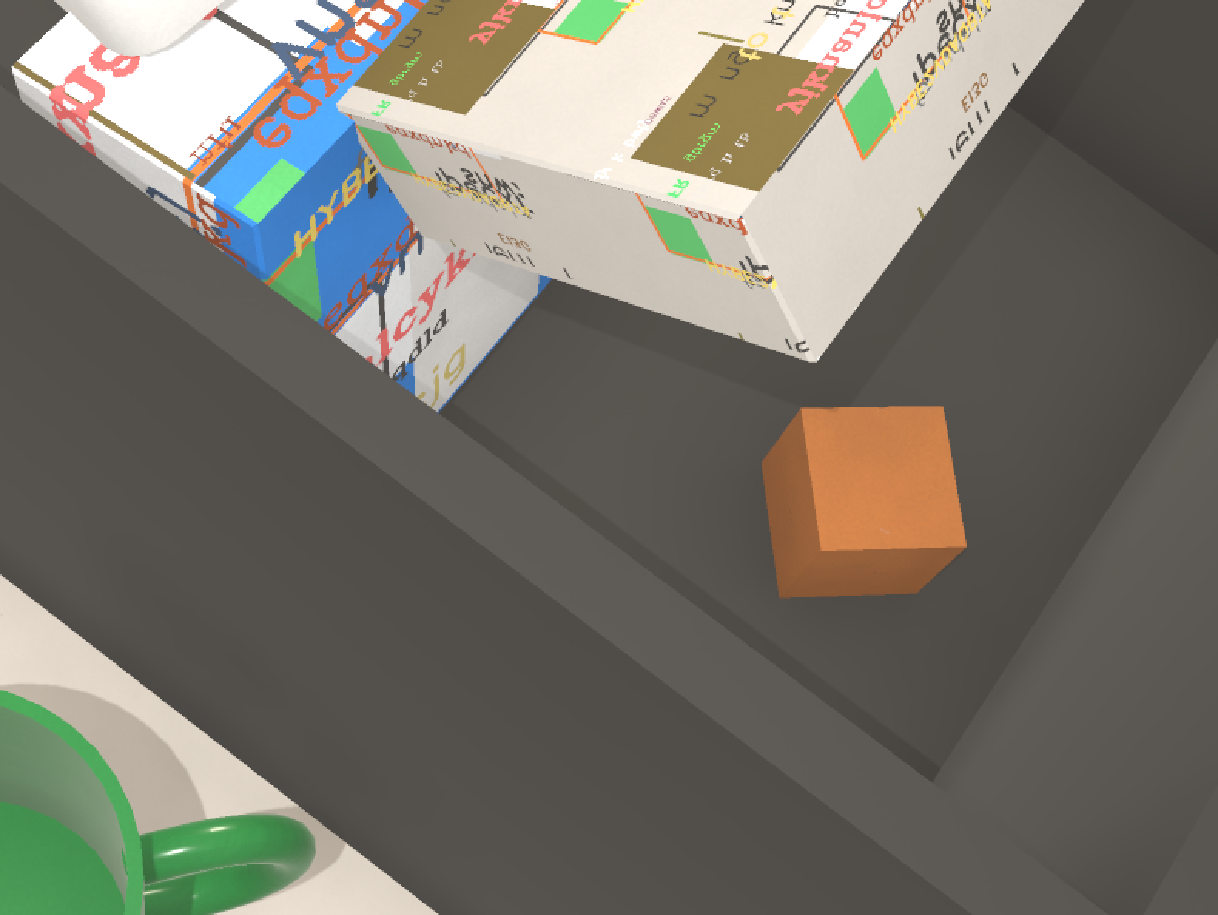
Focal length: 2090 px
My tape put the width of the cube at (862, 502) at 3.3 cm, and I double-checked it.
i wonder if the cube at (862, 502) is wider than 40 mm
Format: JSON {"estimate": false}
